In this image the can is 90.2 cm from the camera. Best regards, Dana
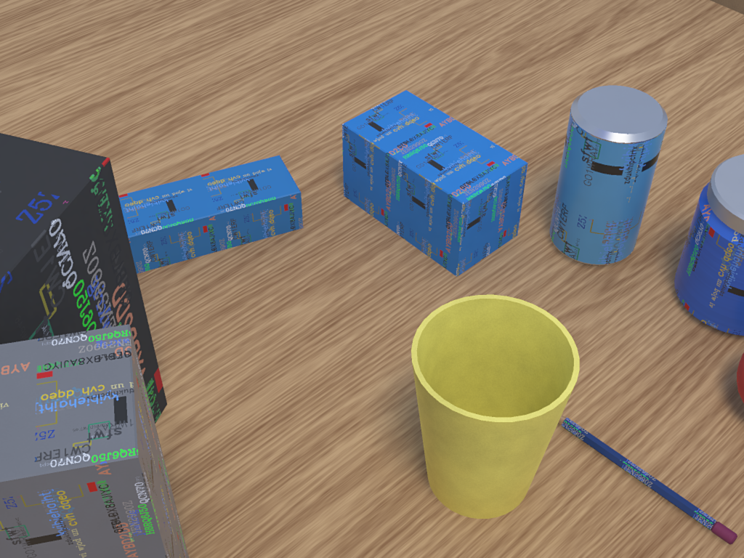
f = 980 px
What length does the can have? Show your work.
Distance = 90.2 cm (from the question)
Opposite edges: (582, 262), (626, 86)
Size in the image = sqrt((626 - 582)**2 + (262 - 86)**2) = 181 px
Real size = distance * size in the image / focal length = 90.2 * 181 / 980 = 16.7 cm
